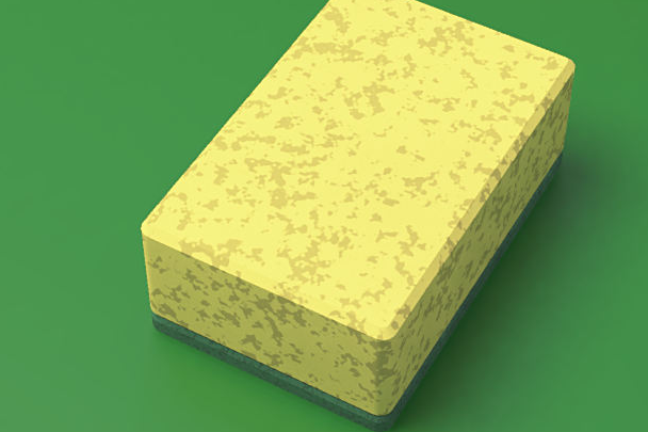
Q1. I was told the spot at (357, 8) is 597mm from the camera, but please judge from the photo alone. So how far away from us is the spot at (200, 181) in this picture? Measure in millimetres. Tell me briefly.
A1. Close to 433 millimetres.

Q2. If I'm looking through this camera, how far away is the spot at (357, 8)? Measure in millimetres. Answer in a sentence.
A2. The camera is 473 millimetres from the spot at (357, 8).

